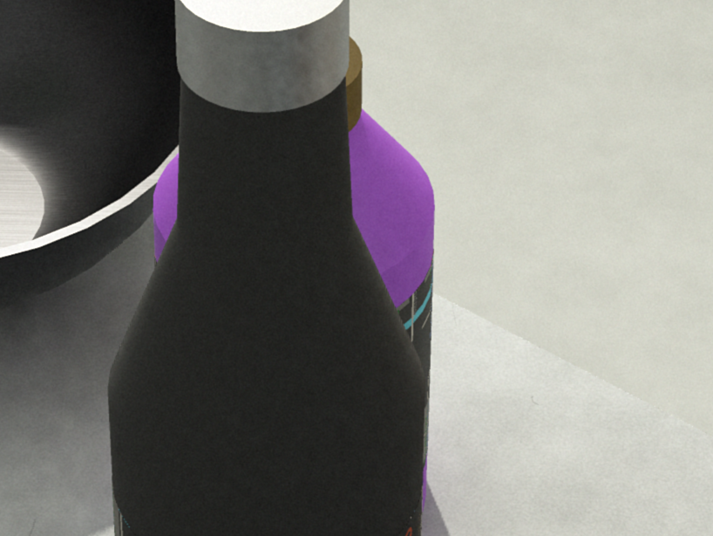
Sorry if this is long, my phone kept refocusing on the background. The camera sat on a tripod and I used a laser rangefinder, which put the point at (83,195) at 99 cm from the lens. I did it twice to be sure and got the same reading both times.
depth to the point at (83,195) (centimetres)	99
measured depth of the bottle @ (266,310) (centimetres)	66.8
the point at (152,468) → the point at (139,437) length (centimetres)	0.7
